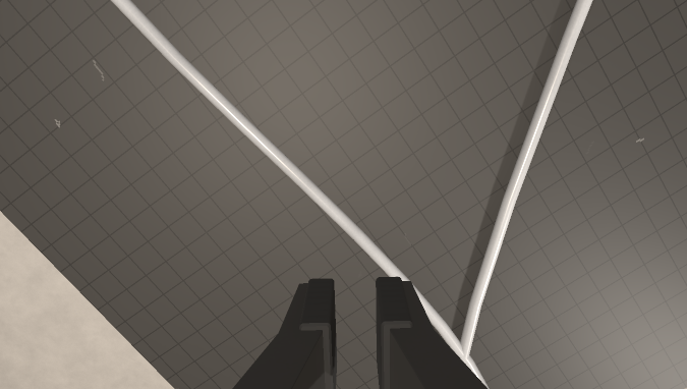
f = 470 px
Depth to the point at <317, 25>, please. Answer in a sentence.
In camera coordinates, the point at <317, 25> has a depth of 20.4 centimeters.
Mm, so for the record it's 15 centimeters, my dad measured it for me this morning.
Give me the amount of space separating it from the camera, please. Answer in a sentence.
The point at <317, 25> is at a depth of 15 centimeters.
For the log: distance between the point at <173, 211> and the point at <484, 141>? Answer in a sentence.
The direct distance between the point at <173, 211> and the point at <484, 141> works out to 11.1 centimeters.
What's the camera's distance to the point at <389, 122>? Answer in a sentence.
The camera sees the point at <389, 122> at a depth of 15.8 centimeters.
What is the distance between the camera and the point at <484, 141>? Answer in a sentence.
In camera coordinates, the point at <484, 141> has a depth of 16 centimeters.
